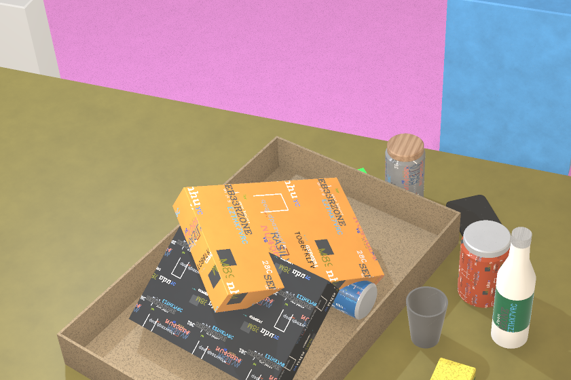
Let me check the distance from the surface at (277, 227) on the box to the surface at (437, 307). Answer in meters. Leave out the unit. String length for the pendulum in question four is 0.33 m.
0.29
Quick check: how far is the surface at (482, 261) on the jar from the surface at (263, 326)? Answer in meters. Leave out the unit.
0.37
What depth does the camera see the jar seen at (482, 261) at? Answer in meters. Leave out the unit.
1.84
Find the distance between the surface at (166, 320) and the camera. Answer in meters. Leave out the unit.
1.85
